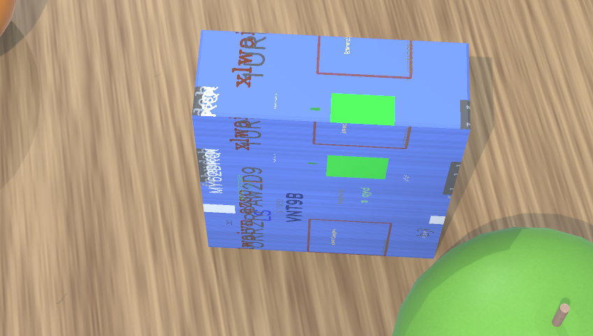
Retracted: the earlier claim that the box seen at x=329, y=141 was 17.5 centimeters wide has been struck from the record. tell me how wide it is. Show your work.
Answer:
Depth ≈ 33.4 cm
Edge pixels: (195, 138), (463, 151)
Size in pixels = √((463 − 195)² + (151 − 138)²) = 268 px
Focal length ≈ 1190 px
Real size = depth × size in pixels ÷ focal length = 33.4 × 268 ÷ 1190 = 7.5 cm
